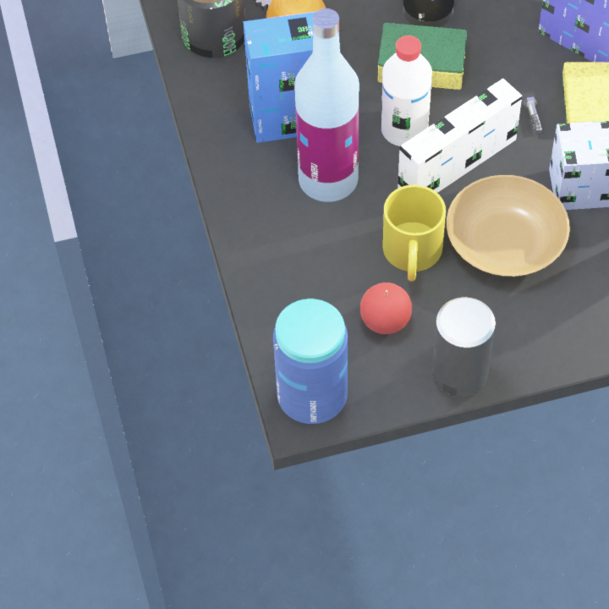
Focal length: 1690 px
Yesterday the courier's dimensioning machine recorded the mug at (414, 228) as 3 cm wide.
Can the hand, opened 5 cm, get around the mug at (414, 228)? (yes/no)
Yes.
